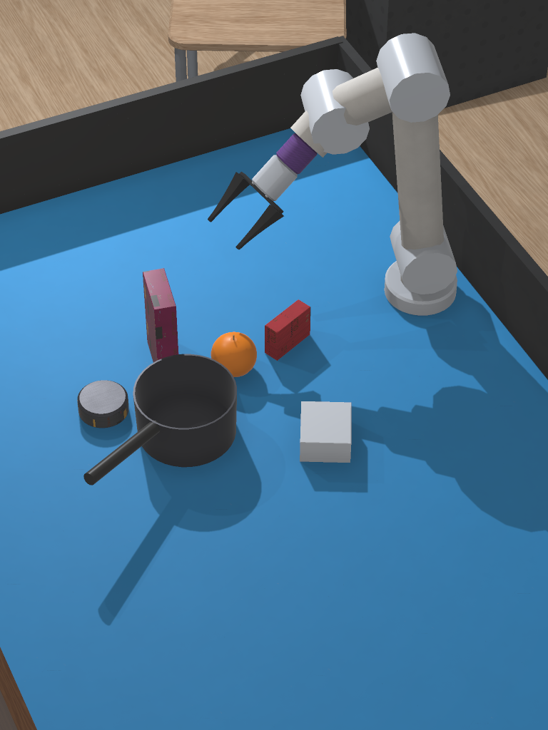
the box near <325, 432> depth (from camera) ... 2.94 m
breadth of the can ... 0.08 m
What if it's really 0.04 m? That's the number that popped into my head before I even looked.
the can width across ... 0.08 m
